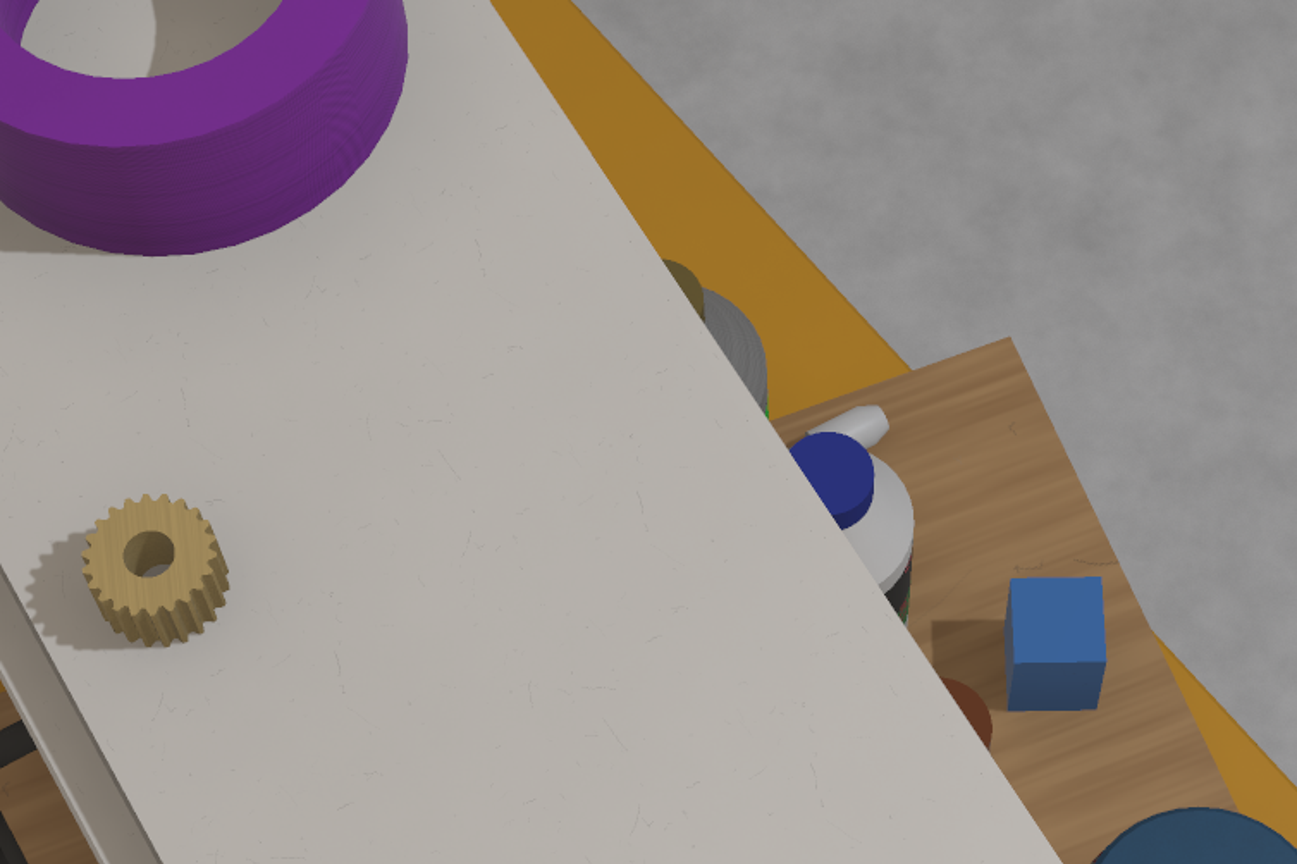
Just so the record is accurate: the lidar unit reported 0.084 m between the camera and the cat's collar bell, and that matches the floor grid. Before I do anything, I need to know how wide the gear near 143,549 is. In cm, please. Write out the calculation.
Depth ≈ 71.2 cm
Edges: (93, 597), (218, 544)
Apparent size = √((218 - 93)² + (597 - 544)²) = 136 px
Focal length ≈ 3280 px
Real size = depth · apparent size / focal length = 71.2 · 136 / 3280 = 3.0 cm
